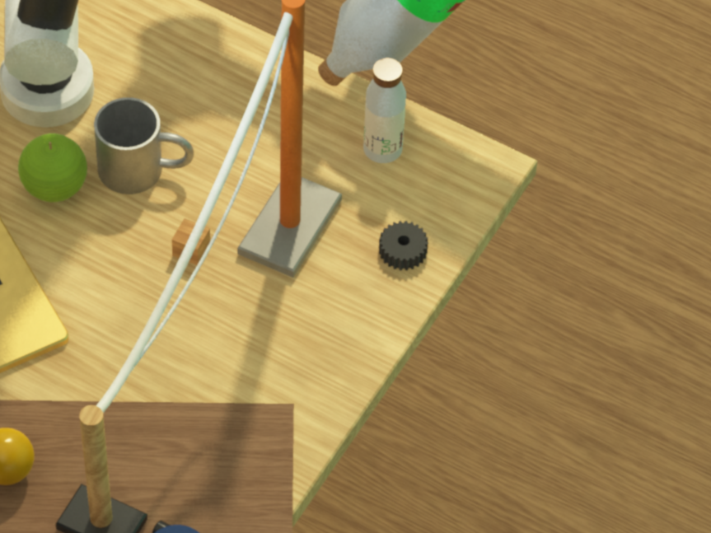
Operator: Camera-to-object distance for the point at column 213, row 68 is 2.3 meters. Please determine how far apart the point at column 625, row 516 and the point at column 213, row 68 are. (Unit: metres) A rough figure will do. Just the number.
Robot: 0.6
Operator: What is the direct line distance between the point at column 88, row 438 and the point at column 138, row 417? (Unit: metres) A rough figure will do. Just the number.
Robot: 0.2
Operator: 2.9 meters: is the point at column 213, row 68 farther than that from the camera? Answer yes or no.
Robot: no
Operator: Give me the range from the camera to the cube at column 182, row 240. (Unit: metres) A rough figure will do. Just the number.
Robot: 2.2
